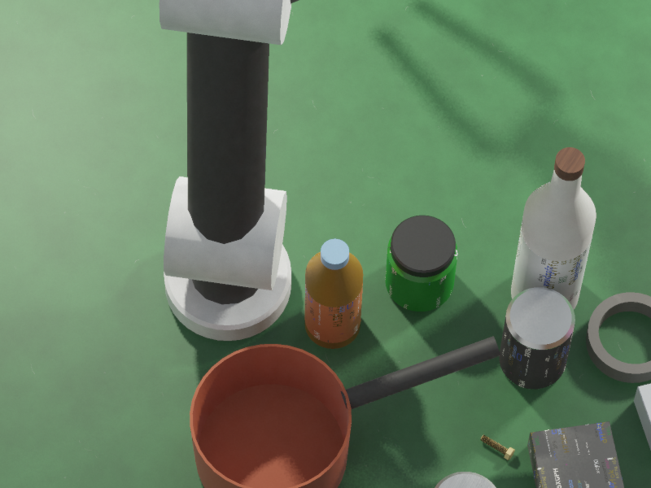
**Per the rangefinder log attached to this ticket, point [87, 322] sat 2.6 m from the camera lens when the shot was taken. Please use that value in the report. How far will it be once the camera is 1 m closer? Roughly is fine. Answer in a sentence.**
That comes to 1.6 m.

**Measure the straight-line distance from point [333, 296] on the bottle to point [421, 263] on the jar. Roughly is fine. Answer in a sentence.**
It comes to 0.1 m.

